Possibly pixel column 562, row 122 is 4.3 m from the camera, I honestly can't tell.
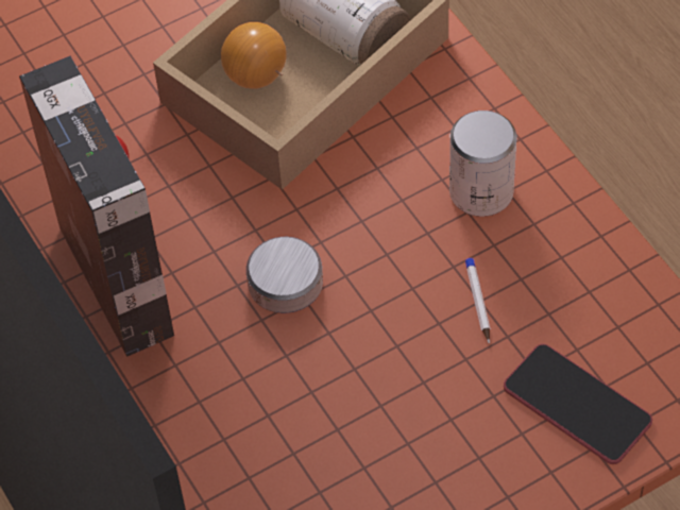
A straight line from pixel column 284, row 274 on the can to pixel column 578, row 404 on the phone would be 0.4 m long.
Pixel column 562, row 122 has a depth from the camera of 3.3 m.
